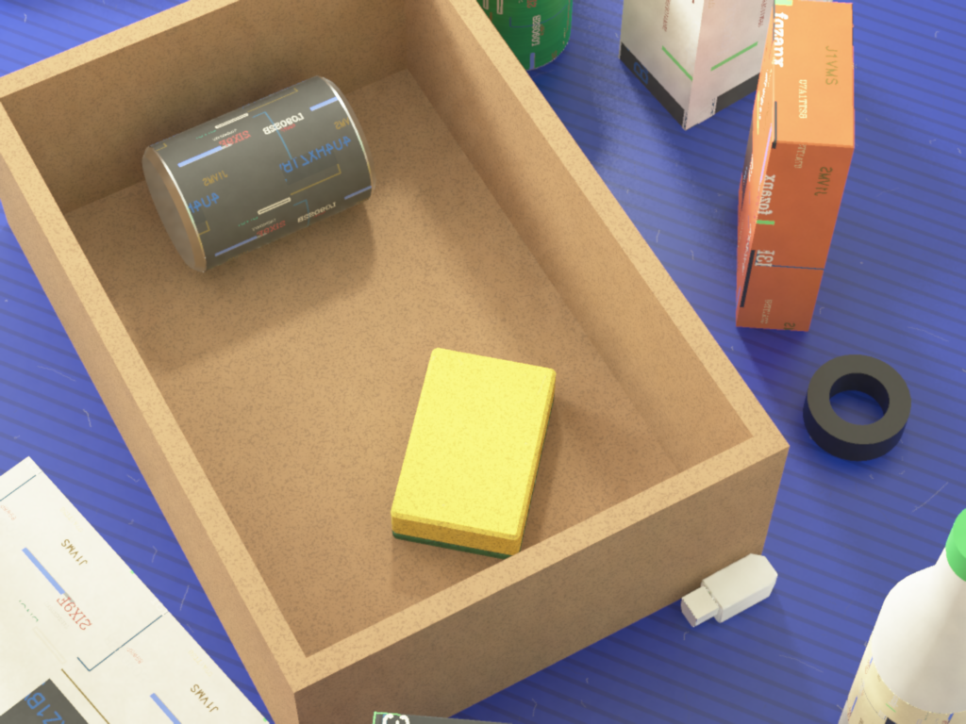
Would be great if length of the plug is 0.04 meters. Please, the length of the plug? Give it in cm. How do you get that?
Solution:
Distance ≈ 113.5 cm
Opposite edges: (685, 615), (772, 568)
Size in pixels = sqrt((772 - 685)^2 + (615 - 568)^2) = 99 px
Focal length ≈ 2250 px
Real size = distance * size in pixels / focal length = 113.5 * 99 / 2250 = 5.0 cm
